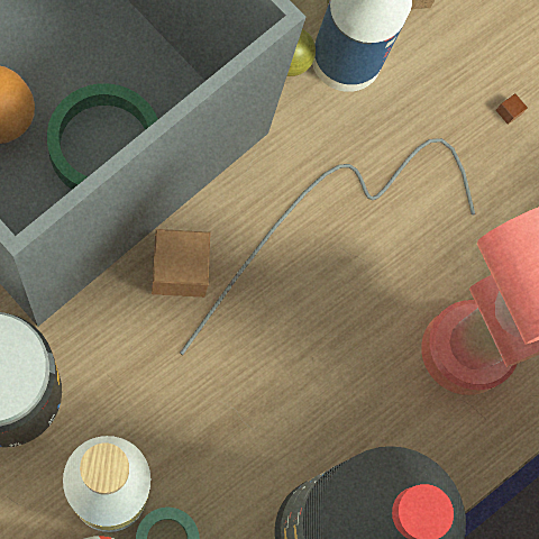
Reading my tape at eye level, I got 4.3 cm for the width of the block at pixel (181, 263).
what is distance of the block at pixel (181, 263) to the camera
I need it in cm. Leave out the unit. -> 93.6
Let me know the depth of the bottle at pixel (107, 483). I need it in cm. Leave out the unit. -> 70.7
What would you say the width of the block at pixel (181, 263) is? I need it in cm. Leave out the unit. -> 4.3
